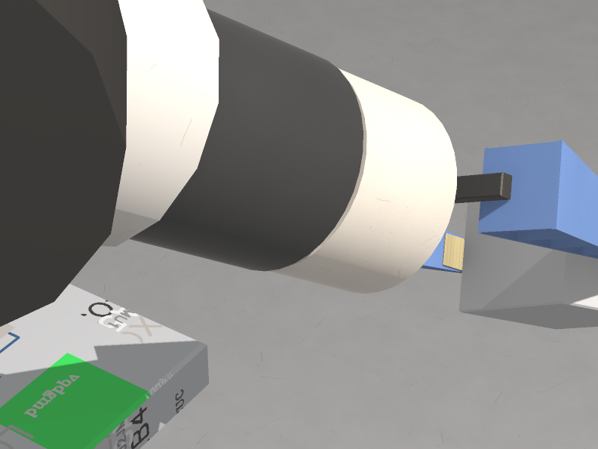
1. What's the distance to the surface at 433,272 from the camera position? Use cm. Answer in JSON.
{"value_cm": 205.4}
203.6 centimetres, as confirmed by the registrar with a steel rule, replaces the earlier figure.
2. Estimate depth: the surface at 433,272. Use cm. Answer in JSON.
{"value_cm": 203.6}
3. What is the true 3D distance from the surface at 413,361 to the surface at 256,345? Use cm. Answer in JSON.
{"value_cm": 21.5}
